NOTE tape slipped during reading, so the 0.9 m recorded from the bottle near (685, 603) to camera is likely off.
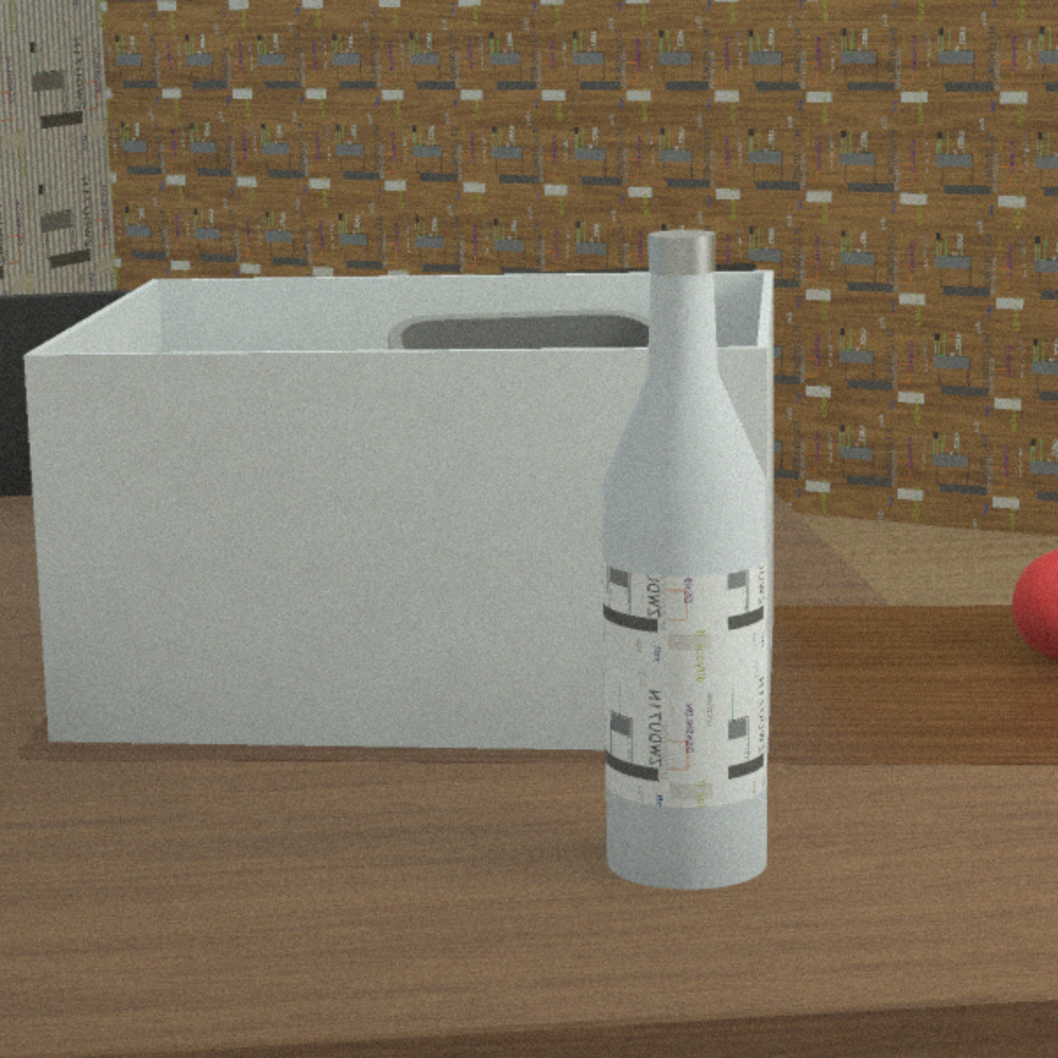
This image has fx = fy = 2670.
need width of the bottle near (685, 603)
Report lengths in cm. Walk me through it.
Depth ≈ 123.1 cm
Opposite edges: (603, 558), (766, 558)
Size in pixels = 766 - 603 = 163 px
Actual size = depth * size in pixels / focal length = 123.1 * 163 / 2670 = 7.5 cm
